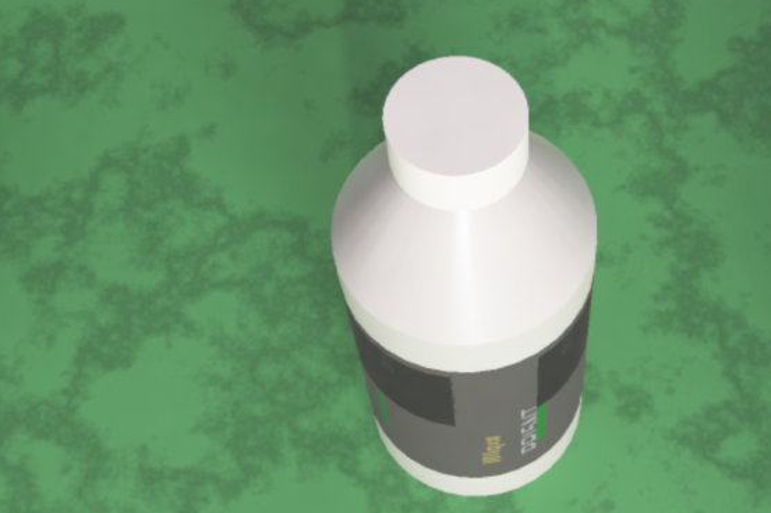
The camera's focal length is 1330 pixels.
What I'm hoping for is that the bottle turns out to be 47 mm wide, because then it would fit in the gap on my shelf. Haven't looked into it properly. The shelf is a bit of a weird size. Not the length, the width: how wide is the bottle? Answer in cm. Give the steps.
Depth ≈ 30.9 cm
Edge pixels: (345, 306), (596, 244)
Apparent size = √((596 - 345)² + (306 - 244)²) = 259 px
Real size = depth · apparent size / focal length = 30.9 · 259 / 1330 = 6.0 cm
